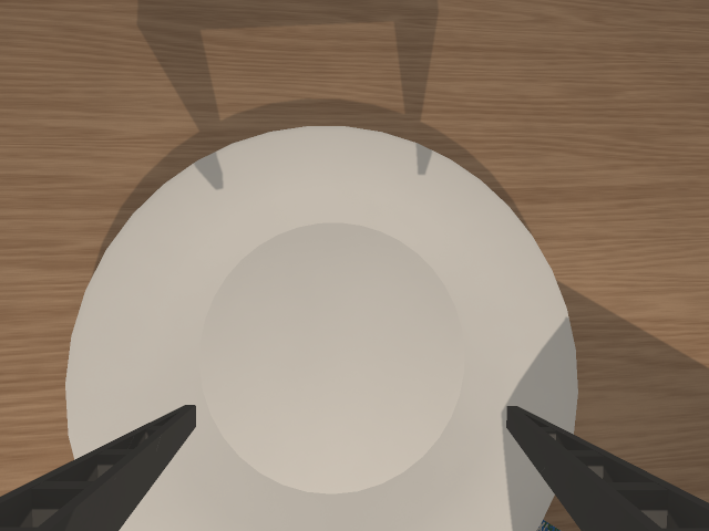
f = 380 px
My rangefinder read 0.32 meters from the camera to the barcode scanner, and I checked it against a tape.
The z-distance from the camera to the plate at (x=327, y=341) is 0.204 meters.
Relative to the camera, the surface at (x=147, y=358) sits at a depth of 0.186 meters.
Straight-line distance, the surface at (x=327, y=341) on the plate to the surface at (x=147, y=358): 0.087 meters.
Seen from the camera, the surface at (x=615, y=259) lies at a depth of 0.24 meters.
